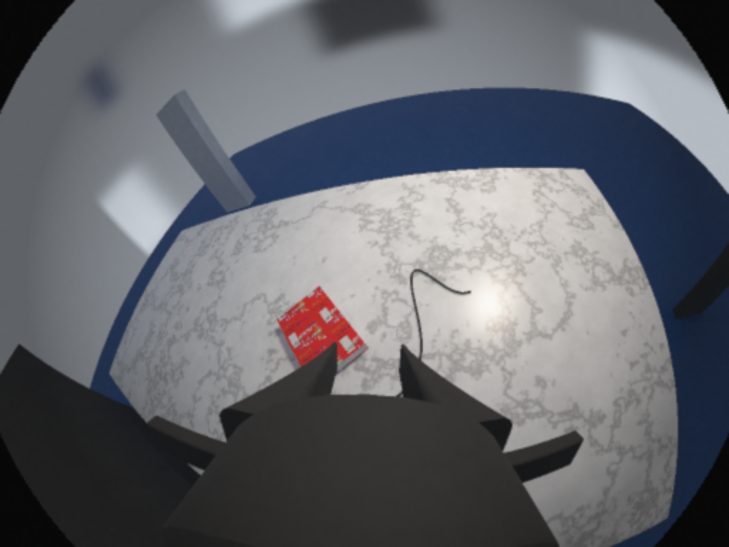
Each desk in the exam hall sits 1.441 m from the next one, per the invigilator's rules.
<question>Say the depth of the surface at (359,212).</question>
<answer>around 0.655 m</answer>
